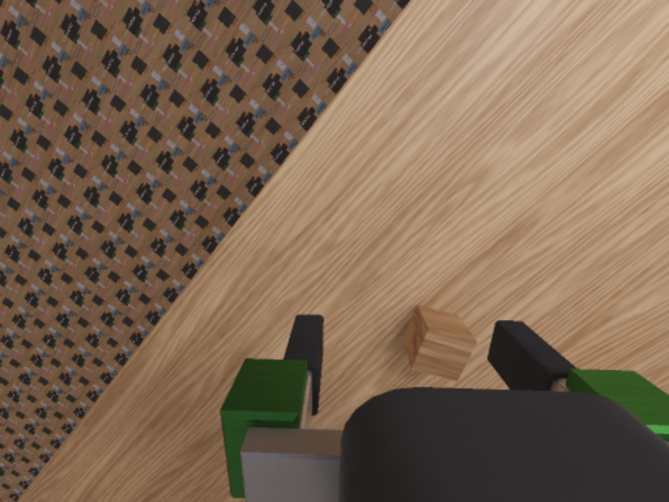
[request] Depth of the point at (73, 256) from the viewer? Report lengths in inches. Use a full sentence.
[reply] Relative to the camera, the point at (73, 256) sits at a depth of 48.2 inches.
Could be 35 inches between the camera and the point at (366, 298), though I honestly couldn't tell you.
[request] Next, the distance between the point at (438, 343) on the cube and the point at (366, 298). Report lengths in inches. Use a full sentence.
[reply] Measured point to point, the point at (438, 343) on the cube and the point at (366, 298) are 2.5 inches apart.
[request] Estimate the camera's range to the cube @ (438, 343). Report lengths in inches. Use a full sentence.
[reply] The z-distance from the camera to the cube @ (438, 343) is 7.9 inches.
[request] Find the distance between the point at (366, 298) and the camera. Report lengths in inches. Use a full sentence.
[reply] The camera is separated from the point at (366, 298) by 9.2 inches.
